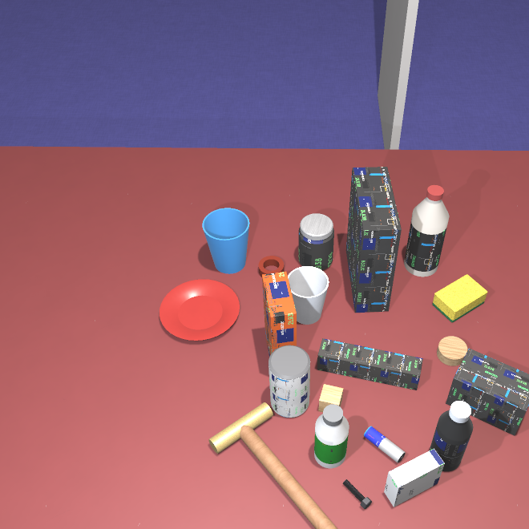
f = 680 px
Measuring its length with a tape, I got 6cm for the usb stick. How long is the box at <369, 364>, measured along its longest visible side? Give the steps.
Distance ≈ 115.3 cm
Opposite edges: (318, 354), (420, 374)
Span in pixels = sqrt((420 - 318)^2 + (374 - 354)^2) = 104 px
Actual span = distance * span in pixels / focal length = 115.3 * 104 / 680 = 17.6 cm
